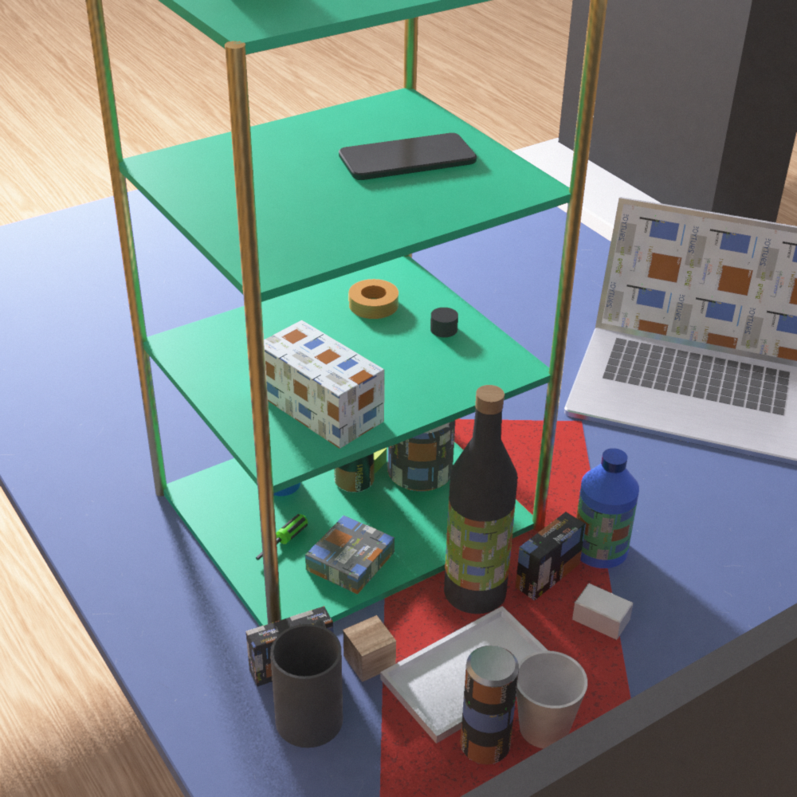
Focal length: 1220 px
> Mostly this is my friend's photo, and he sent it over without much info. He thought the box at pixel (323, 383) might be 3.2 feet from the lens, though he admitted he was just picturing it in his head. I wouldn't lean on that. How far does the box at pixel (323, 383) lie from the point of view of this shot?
4.2 feet
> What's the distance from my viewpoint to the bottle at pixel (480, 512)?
4.4 feet
